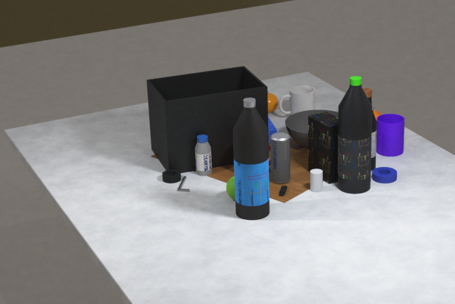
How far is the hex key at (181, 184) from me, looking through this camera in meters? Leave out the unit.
2.8
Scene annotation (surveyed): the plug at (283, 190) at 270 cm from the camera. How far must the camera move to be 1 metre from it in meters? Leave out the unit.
1.7
